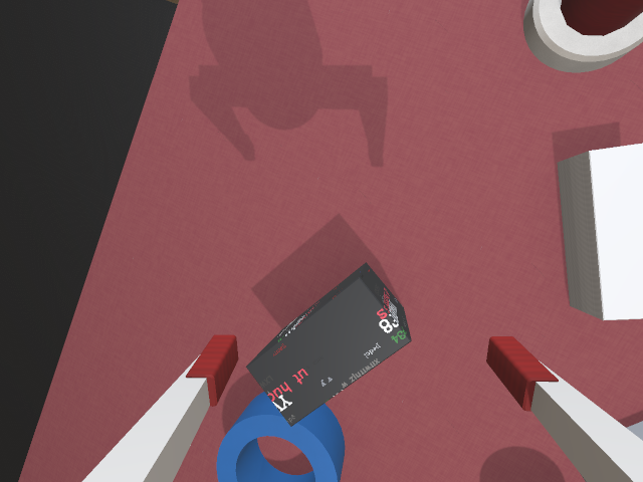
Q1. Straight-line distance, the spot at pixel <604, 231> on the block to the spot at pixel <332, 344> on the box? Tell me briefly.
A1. ~8.3 inches

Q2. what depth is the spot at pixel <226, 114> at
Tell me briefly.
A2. The depth is 12.5 inches.

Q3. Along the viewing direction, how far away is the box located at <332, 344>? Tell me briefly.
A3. The depth is 8.5 inches.

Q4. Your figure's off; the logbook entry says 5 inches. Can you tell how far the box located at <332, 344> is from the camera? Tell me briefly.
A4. That's 5 inches.

